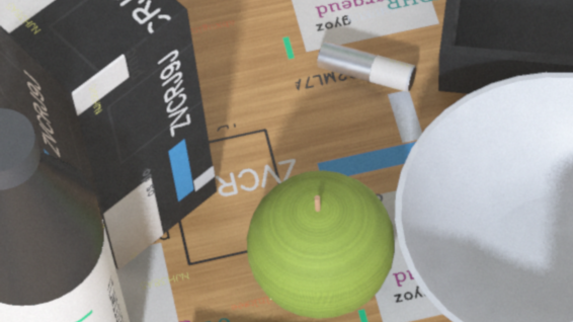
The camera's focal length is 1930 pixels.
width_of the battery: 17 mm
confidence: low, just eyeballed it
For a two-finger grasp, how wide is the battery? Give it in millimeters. approx. 14 mm
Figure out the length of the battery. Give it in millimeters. approx. 52 mm
